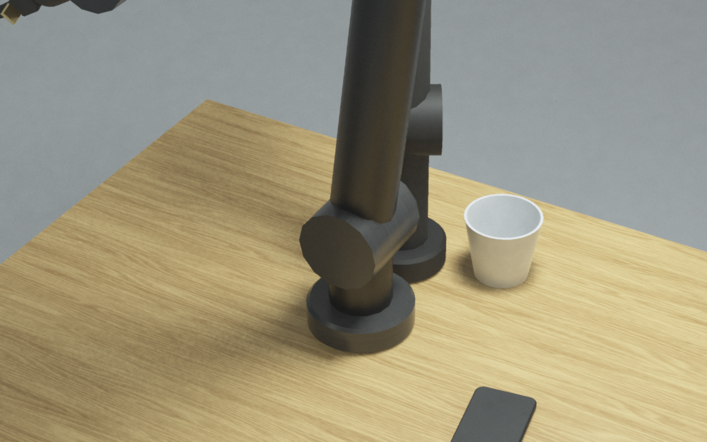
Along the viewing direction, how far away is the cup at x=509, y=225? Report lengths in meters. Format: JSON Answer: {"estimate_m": 1.98}
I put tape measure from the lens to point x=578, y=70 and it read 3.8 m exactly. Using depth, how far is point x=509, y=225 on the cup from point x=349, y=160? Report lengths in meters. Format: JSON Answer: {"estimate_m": 0.32}
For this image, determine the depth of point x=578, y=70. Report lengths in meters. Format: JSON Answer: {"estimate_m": 3.8}
